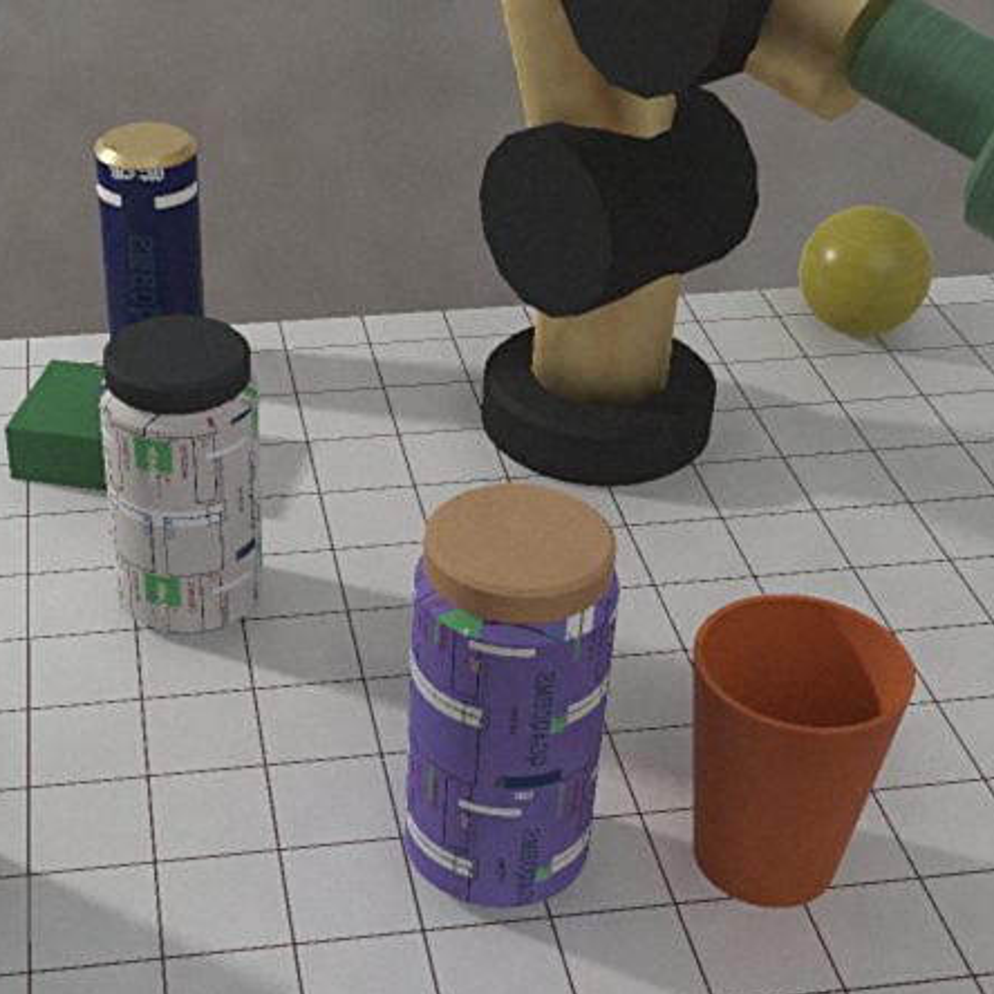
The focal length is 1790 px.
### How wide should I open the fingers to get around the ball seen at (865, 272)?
Around 7.1 cm across.

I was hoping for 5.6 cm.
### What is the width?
Around 7.1 cm, I'd say.

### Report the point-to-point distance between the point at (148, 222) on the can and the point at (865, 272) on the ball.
Around 39.2 cm.

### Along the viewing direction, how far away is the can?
It's about 92.2 cm away.

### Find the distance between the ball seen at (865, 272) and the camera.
98 cm or so.

